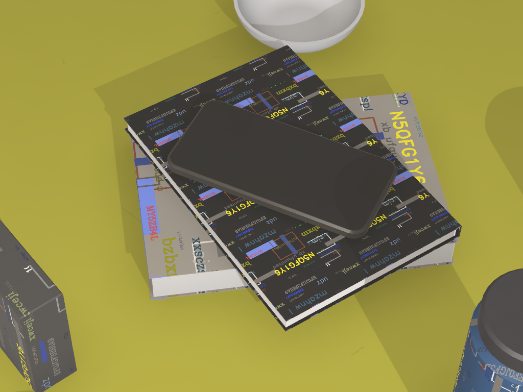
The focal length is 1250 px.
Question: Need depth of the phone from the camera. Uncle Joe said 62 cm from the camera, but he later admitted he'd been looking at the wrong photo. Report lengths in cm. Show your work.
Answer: True size ≈ 14.9 cm
Edges: (185, 130), (381, 203)
Size in the image = √((381 − 185)² + (203 − 130)²) = 209 px
Depth = focal length × true size ÷ size in the image = 1250 × 14.9 ÷ 209 = 89.1 cm
